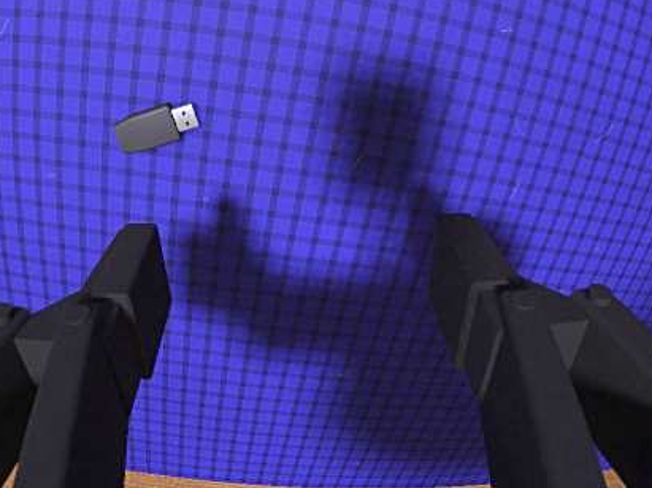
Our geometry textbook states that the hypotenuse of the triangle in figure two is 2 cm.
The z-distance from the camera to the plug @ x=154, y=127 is 15.4 cm.
